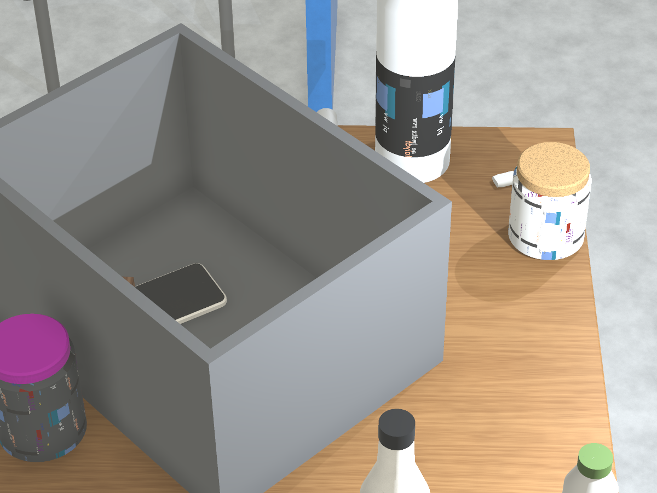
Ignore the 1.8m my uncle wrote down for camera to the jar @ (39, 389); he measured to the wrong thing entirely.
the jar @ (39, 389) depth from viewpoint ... 1.53m
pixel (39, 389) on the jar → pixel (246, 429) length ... 0.2m
